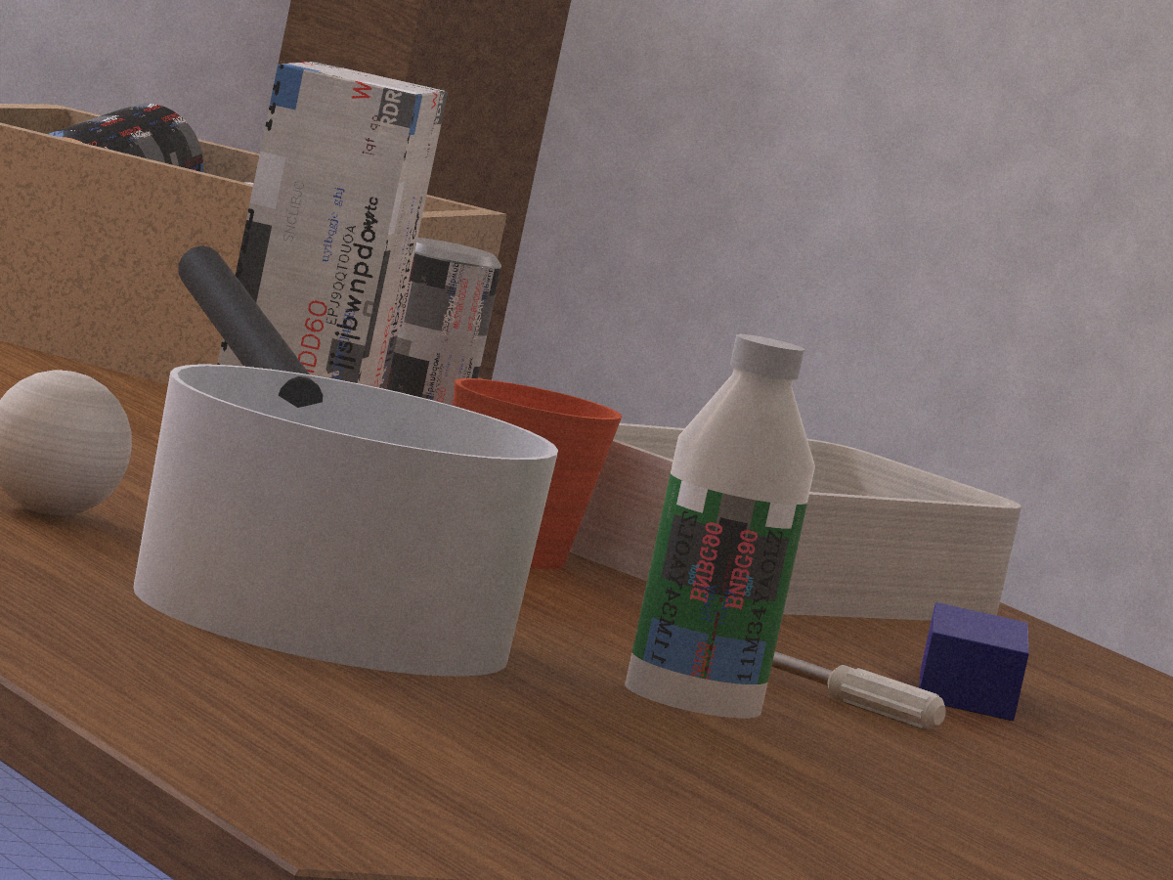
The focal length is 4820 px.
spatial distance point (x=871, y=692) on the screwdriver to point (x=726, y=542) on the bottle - 0.13 m
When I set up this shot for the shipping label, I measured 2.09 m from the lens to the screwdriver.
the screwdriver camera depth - 2.09 m
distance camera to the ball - 2.12 m
